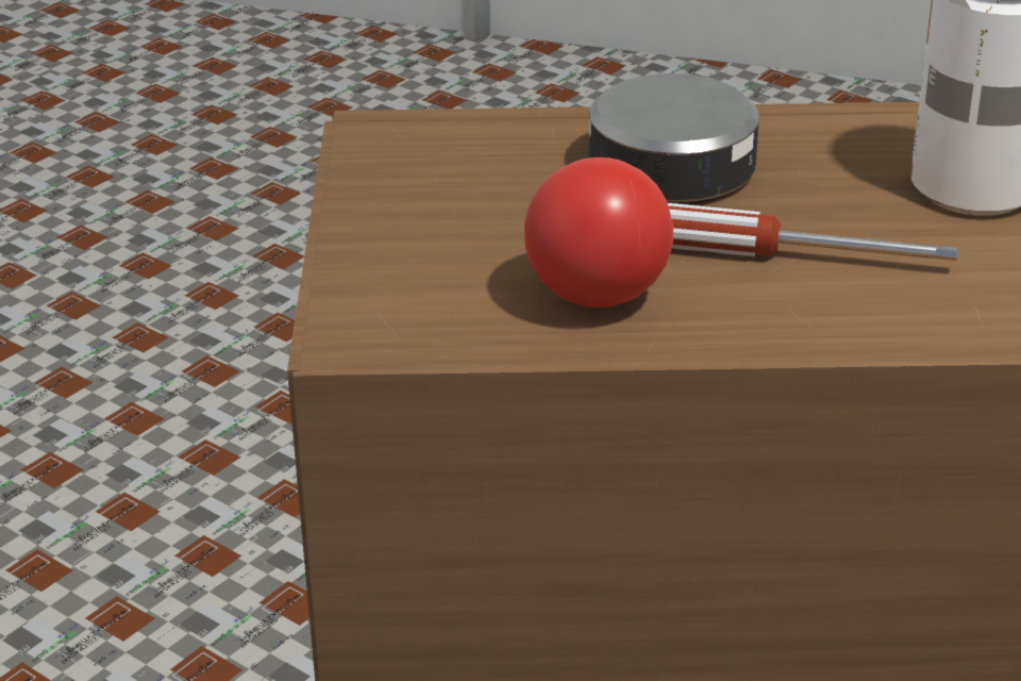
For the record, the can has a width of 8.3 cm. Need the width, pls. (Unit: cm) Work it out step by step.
Real size = 8.3 cm (given)
There's nothing to calculate: the width is 8.3 cm.
